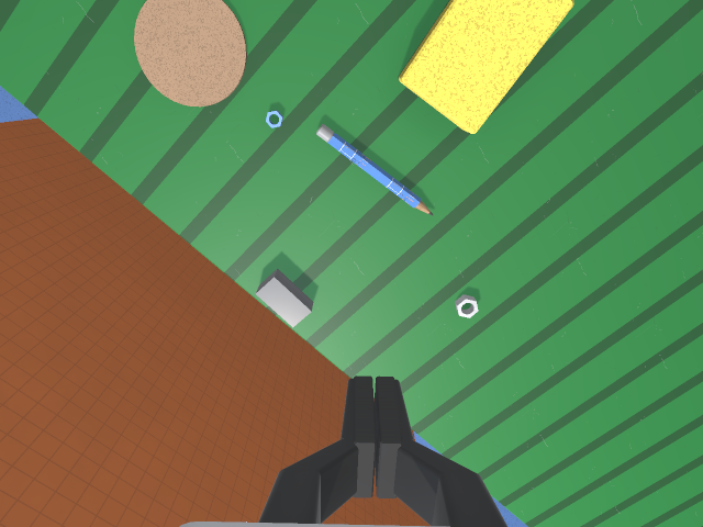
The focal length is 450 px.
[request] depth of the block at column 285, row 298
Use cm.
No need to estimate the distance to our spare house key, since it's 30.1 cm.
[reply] 42.4 cm.
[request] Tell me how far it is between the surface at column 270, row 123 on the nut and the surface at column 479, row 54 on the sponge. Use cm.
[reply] 17.3 cm.
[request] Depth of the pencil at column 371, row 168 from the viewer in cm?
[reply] 38.9 cm.
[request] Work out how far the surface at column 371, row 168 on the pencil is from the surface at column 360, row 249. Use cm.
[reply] 8 cm.
